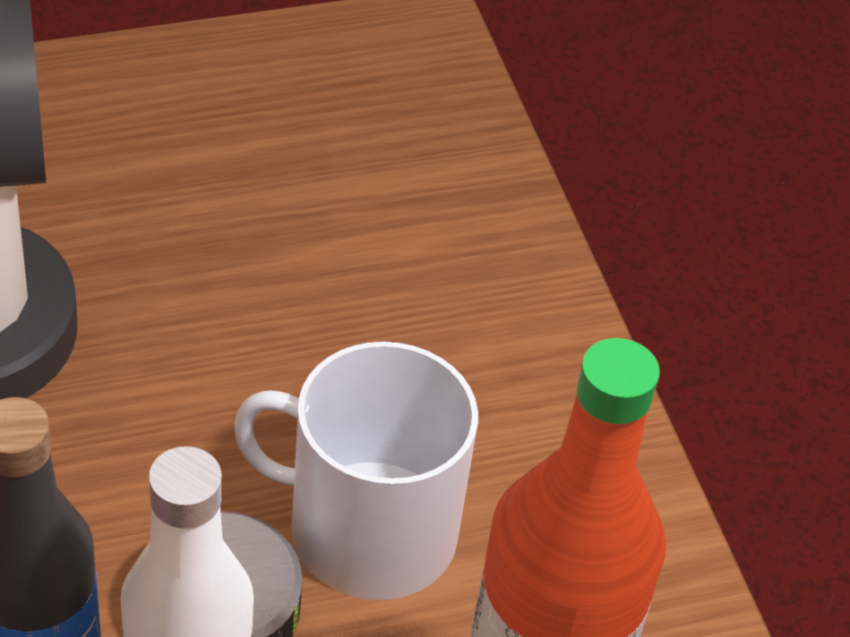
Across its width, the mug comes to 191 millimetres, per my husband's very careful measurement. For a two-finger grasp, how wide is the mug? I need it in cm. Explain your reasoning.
Physical span ≈ 19.1 cm (as stated)
There's nothing to calculate: the width is 19.1 cm.
